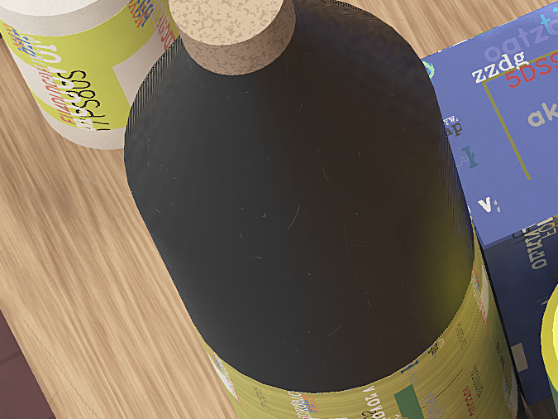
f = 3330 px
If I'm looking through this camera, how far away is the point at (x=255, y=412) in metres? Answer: ~0.999 metres
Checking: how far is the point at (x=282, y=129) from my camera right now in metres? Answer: ~0.866 metres
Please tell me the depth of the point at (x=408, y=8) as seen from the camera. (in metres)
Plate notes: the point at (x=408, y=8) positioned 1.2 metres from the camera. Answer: 1.2 metres
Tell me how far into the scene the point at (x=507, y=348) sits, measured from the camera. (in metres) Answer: ~1.062 metres
